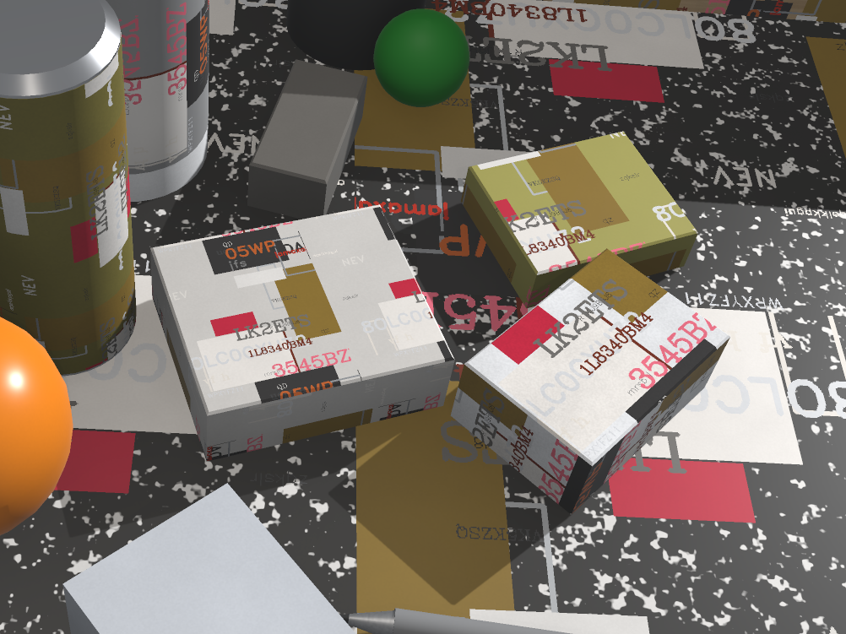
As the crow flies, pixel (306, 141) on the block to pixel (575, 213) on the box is 10.6 cm.
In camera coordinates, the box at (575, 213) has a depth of 50.3 cm.
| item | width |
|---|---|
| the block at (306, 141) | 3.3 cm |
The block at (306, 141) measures 3.3 cm across.
